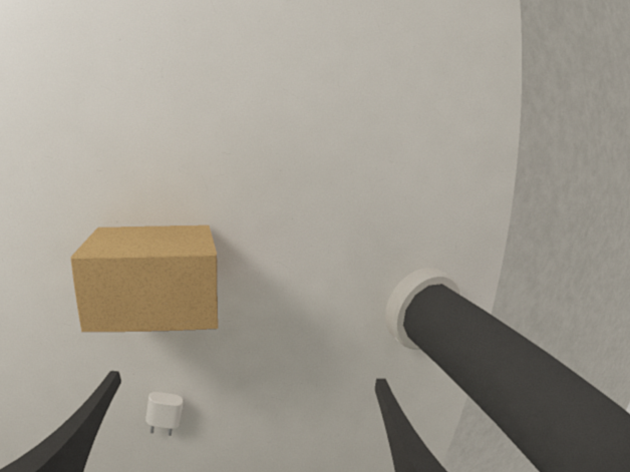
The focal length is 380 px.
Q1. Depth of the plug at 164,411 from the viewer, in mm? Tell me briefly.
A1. The plug at 164,411 is at a depth of 322 mm.

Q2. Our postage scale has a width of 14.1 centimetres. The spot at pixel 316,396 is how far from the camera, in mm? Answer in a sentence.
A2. Along the camera's viewing axis, the spot at pixel 316,396 is 395 mm out.

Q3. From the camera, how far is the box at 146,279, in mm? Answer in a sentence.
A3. The box at 146,279 has a depth from the camera of 224 mm.

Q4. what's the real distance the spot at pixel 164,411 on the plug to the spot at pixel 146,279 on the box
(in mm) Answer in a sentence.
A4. The segment joining the spot at pixel 164,411 on the plug and the spot at pixel 146,279 on the box has a length of 177 mm.

